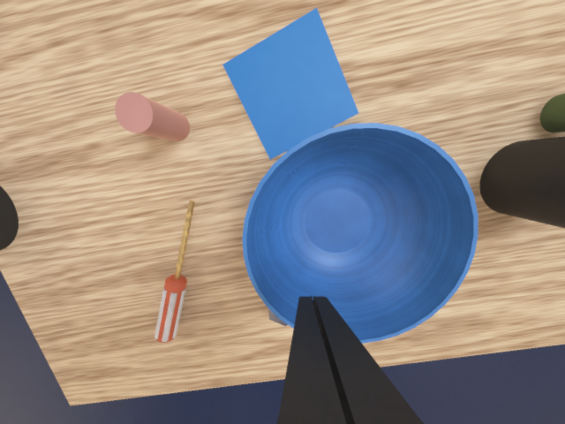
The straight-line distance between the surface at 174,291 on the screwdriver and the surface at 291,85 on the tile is 22.7 centimeters.
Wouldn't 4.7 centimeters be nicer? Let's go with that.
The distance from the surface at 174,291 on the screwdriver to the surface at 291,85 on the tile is 22.7 centimeters.
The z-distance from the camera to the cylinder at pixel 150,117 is 14.6 centimeters.
